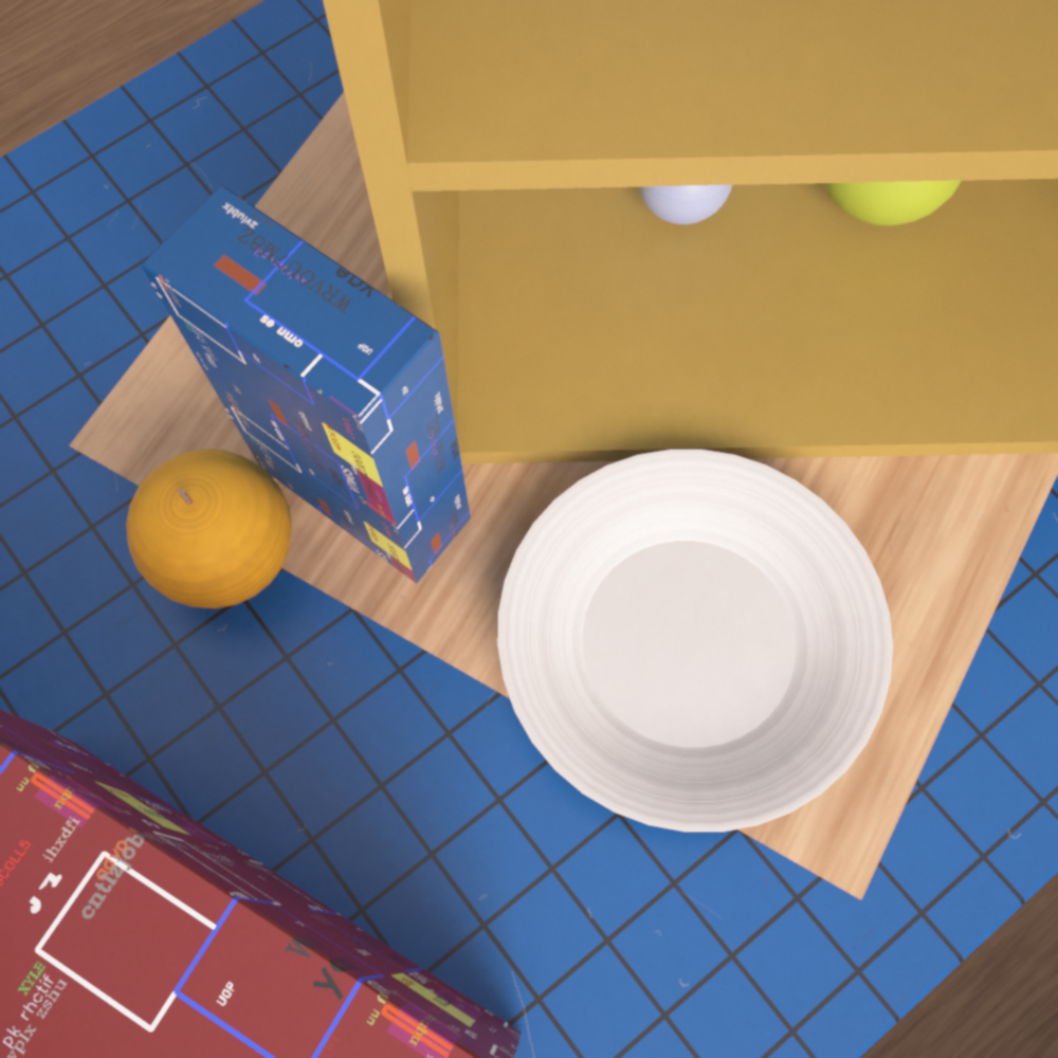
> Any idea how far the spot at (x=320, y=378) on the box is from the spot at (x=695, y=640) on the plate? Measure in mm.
Roughly 204 millimetres.
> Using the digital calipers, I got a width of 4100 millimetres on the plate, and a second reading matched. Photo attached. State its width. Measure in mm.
About 153 millimetres, going by the photo. Is 4100 millimetres a typo?
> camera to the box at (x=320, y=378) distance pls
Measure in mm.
I'd estimate 336 millimetres.
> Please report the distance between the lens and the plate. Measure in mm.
467 millimetres.
